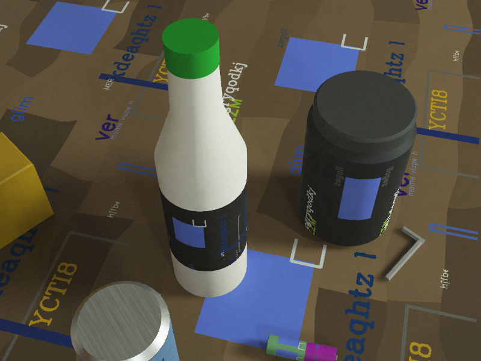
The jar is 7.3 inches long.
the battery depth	22.4 inches
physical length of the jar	7.3 inches
